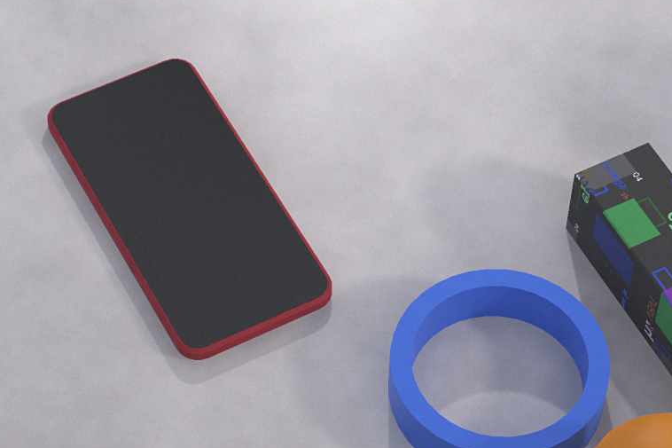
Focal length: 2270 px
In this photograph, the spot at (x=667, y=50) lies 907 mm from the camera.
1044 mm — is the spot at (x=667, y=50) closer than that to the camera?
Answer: Yes
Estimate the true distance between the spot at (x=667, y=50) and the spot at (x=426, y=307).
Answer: The 3D distance between the spot at (x=667, y=50) and the spot at (x=426, y=307) comes to 171 mm.
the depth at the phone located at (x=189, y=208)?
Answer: The distance between the lens and the phone located at (x=189, y=208) is 850 mm.
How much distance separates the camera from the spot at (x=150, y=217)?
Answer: The spot at (x=150, y=217) has a depth from the camera of 848 mm.
